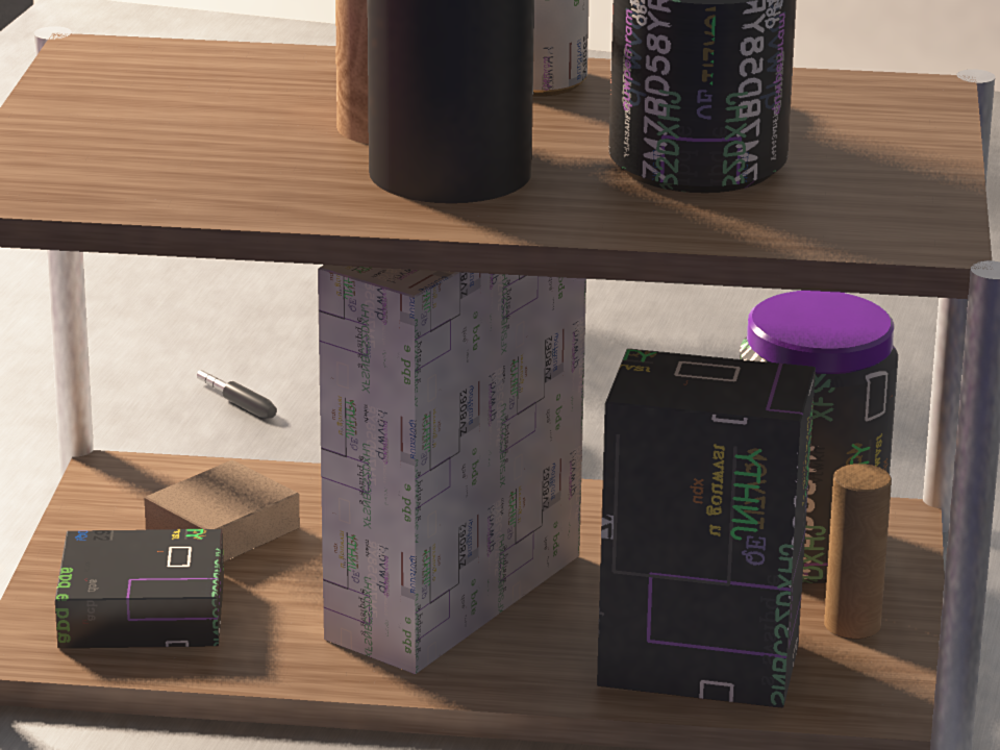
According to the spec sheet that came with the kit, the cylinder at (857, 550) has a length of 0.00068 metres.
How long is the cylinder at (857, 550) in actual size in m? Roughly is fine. Roughly 0.1 metres. The 0.00068 metres figure must have the wrong number or unit.
